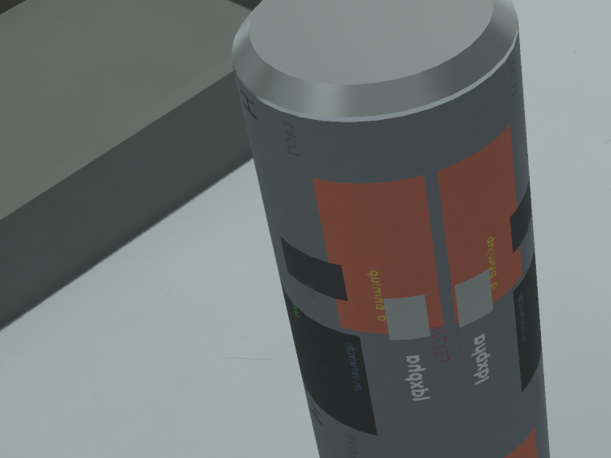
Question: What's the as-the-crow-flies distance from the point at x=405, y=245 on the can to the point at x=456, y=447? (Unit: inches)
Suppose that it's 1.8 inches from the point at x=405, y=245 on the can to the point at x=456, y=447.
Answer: 1.8 inches

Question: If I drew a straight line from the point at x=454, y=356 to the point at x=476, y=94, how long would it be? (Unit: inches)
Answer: about 1.9 inches

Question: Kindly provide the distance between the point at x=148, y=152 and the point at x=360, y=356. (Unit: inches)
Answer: about 5.3 inches

